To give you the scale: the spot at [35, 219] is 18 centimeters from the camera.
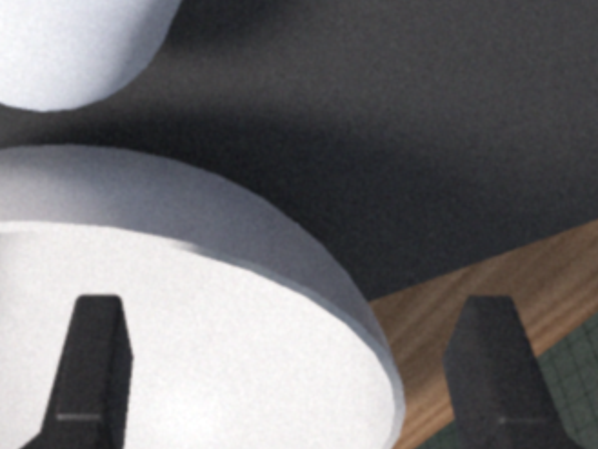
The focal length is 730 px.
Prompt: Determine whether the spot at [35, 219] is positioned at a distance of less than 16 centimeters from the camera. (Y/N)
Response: N

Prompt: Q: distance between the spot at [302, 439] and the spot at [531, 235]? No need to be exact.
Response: 13 centimeters

